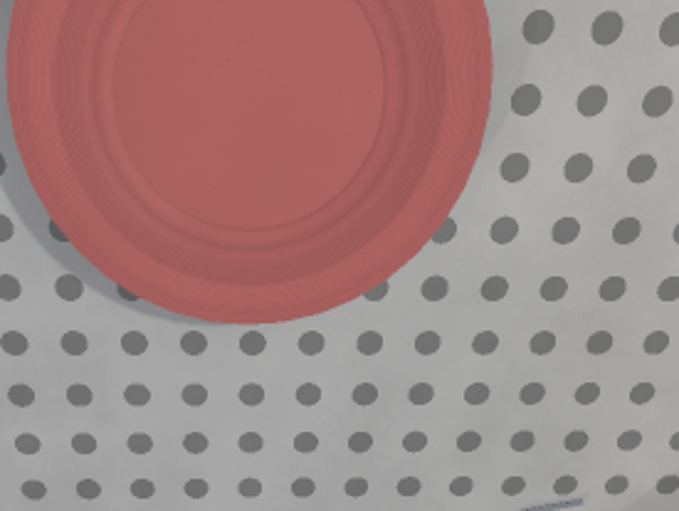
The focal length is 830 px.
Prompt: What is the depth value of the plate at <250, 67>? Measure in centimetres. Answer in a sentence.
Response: It's about 38.8 cm away.

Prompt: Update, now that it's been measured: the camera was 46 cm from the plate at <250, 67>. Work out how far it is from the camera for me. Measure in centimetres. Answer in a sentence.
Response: The camera is 46 cm from the plate at <250, 67>.

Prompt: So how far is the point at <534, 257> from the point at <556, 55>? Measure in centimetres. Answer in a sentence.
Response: It comes to 11.6 cm.

